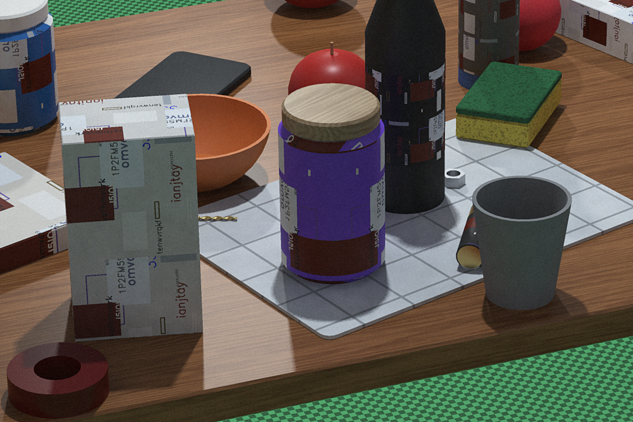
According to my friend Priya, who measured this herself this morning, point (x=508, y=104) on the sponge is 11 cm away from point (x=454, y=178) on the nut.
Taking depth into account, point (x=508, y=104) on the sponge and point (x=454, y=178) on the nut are 11 cm apart.
